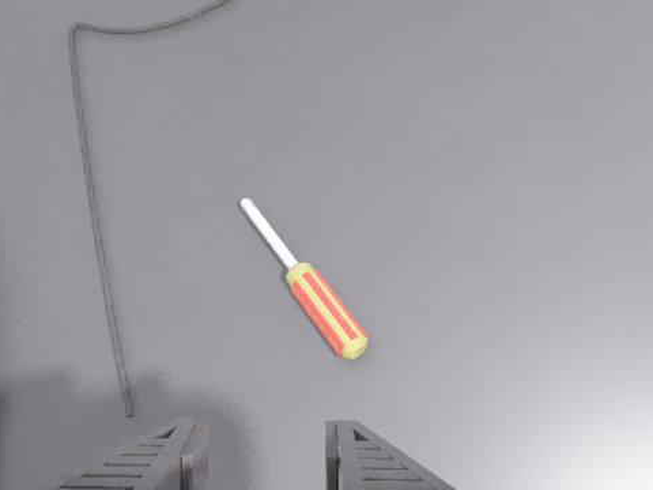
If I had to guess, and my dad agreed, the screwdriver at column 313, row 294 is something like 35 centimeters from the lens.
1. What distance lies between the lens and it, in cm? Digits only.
38.7
